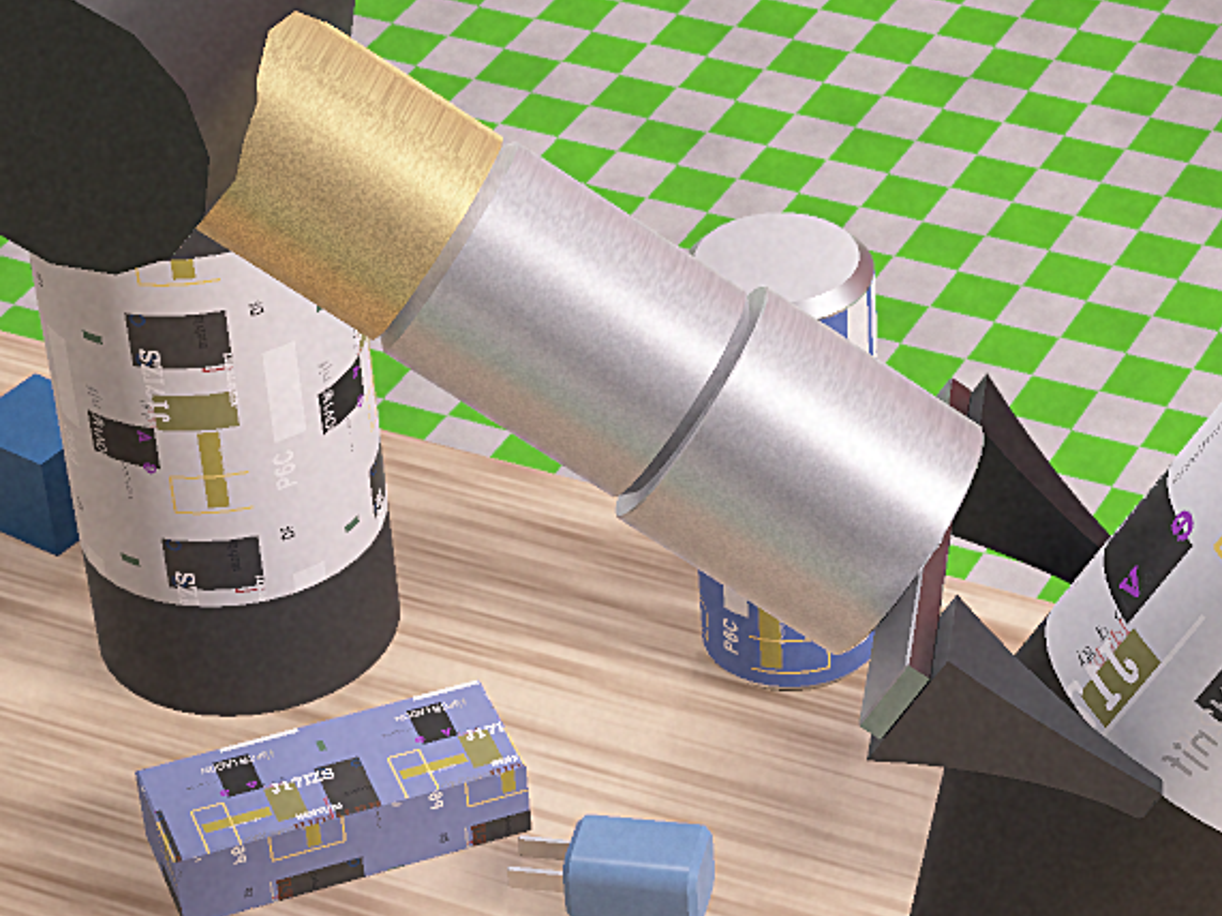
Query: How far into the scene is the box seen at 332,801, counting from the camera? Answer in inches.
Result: approximately 43.9in
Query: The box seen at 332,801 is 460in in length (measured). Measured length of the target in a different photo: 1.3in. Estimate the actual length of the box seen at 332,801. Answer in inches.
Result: About 4in, going by the photo. Is 460in a typo?
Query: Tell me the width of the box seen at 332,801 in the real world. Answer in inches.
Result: approximately 1.8in
